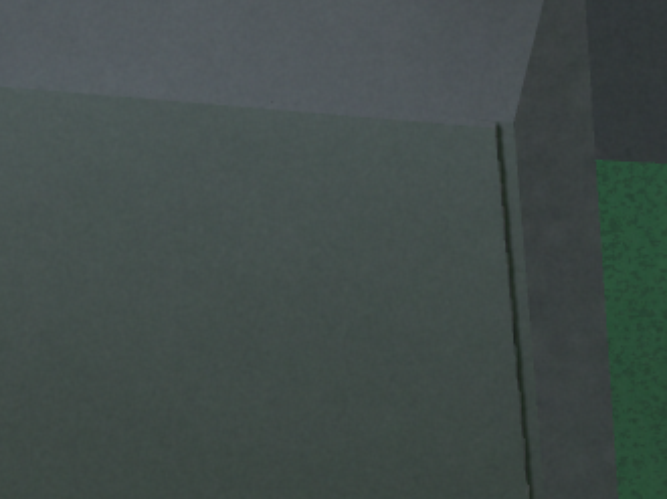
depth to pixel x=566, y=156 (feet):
7
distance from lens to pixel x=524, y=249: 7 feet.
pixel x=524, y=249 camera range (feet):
7
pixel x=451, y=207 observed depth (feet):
7
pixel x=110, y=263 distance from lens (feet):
7
